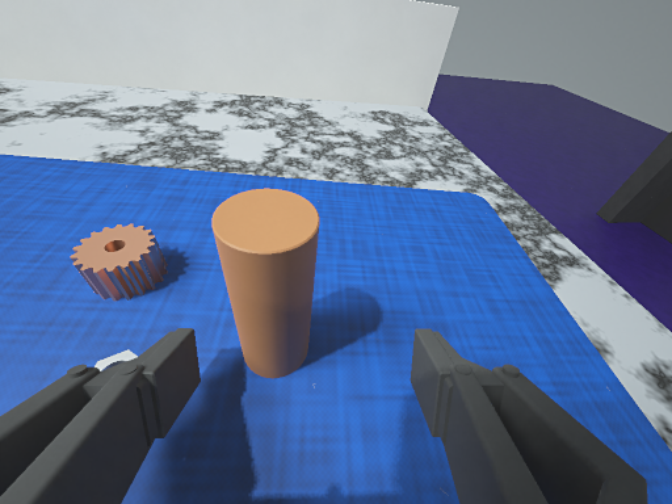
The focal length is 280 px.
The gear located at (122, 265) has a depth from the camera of 141 mm.
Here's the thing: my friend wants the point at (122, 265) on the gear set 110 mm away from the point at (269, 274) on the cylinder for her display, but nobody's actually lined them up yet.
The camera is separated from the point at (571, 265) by 217 mm.
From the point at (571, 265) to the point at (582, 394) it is 111 mm.
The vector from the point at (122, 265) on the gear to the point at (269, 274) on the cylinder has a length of 104 mm.
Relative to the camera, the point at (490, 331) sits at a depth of 165 mm.
